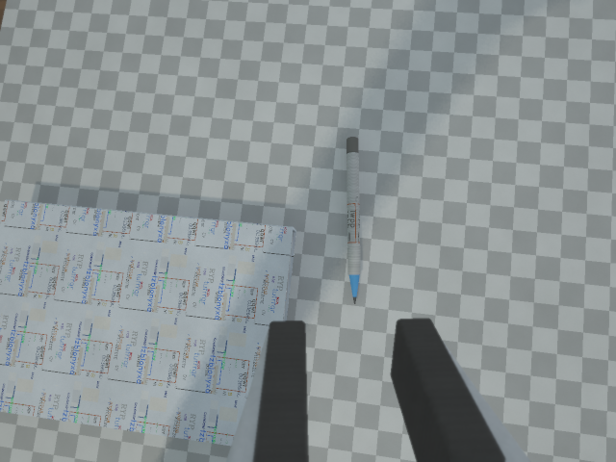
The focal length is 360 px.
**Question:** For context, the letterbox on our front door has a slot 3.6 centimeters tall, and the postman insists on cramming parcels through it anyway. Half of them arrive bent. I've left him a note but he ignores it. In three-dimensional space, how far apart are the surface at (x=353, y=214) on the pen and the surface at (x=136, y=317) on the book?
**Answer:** That's roughly 19.5 centimeters.

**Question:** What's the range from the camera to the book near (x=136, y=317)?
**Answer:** It's 28.9 centimeters away.

